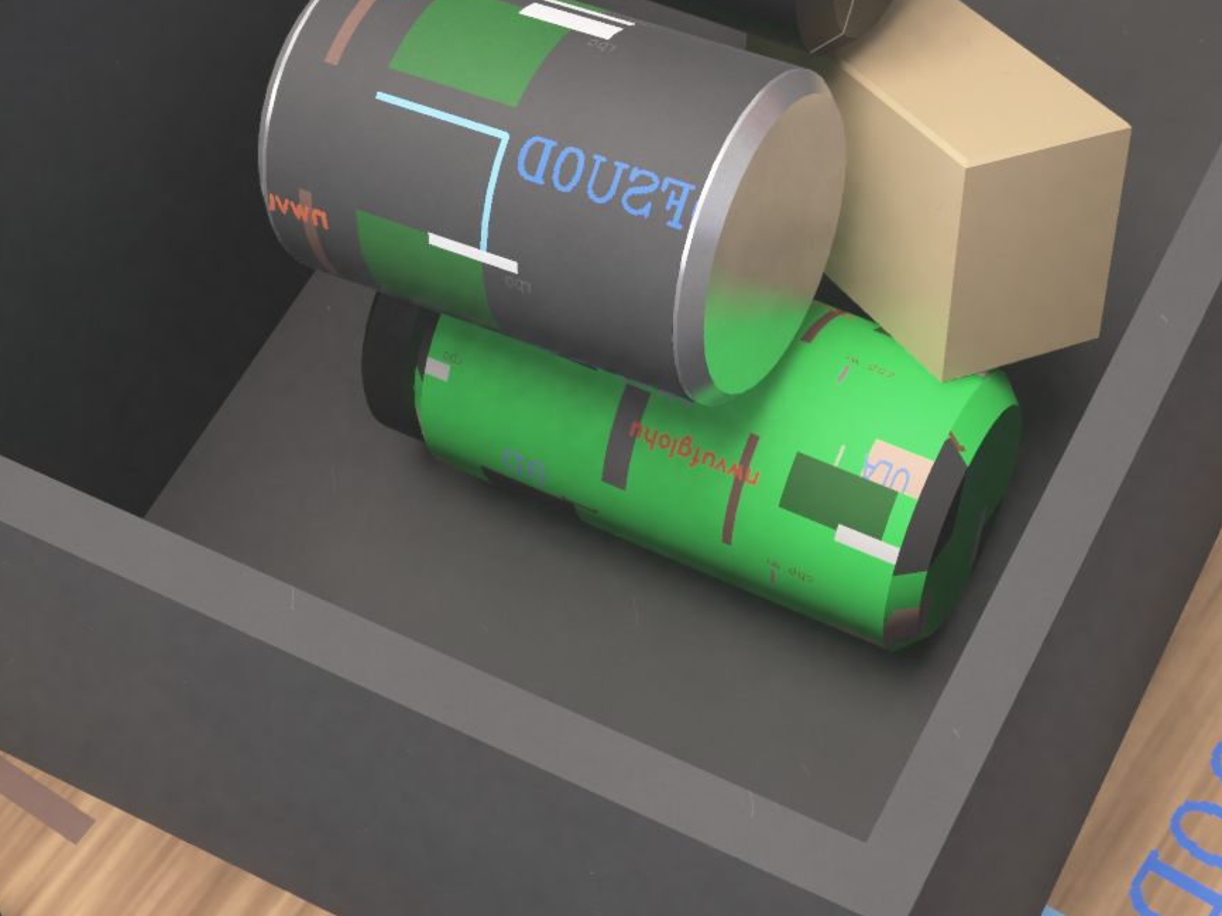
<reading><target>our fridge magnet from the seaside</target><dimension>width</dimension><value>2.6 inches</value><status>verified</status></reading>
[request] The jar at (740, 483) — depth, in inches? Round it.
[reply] around 22 inches
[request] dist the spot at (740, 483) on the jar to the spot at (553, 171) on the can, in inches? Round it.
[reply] around 4 inches
